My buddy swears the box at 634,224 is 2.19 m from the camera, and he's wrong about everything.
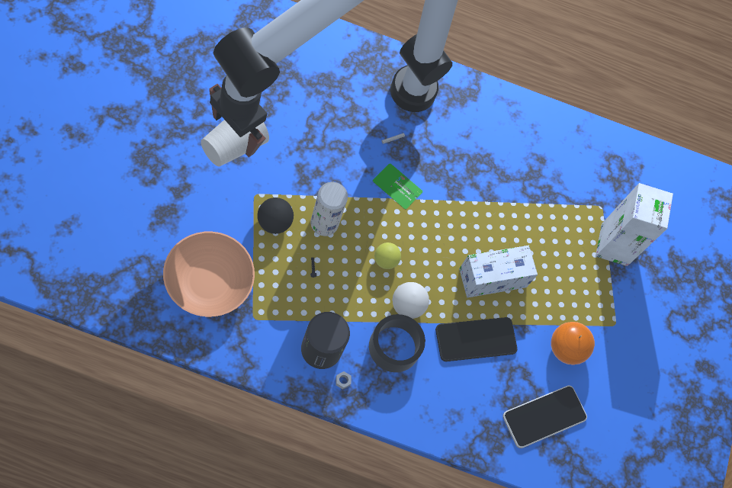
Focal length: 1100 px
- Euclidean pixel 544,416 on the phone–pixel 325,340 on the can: 0.43 m.
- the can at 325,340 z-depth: 1.86 m.
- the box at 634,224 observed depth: 1.96 m.
